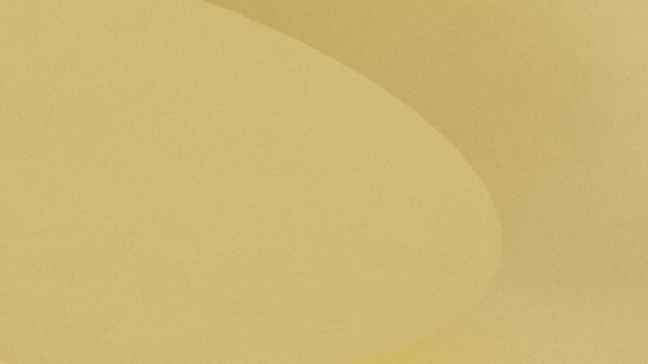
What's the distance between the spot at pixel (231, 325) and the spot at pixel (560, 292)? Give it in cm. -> 4.4 centimeters
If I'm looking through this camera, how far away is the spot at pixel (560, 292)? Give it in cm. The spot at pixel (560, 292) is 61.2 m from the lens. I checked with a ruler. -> It looks closer to 61.2 centimeters, so I'd double-check that 61.2 m.
